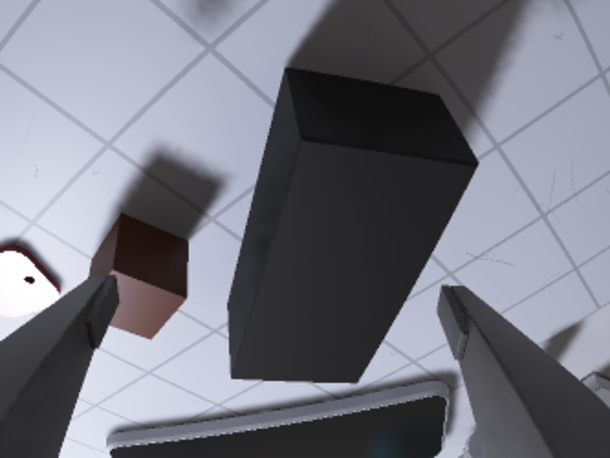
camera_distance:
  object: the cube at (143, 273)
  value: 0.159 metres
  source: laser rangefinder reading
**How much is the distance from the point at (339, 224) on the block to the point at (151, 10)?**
0.069 metres.

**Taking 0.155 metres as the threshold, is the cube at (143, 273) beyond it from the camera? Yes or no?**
Yes.

